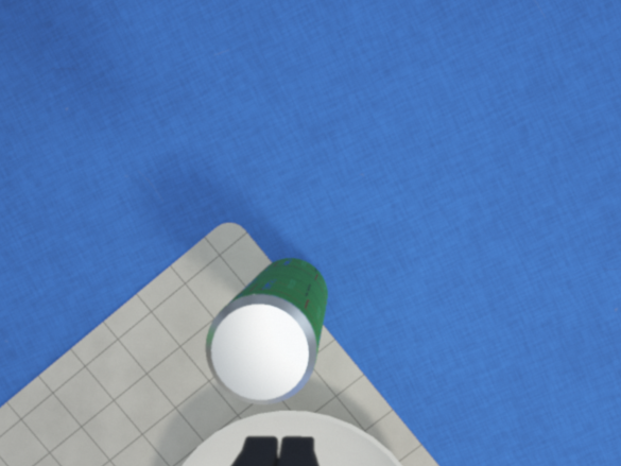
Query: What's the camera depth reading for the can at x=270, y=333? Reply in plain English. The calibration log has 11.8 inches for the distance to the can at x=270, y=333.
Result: It's 11.8 inches away.
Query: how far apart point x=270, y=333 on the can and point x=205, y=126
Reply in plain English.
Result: Straight line: 9.4 inches.
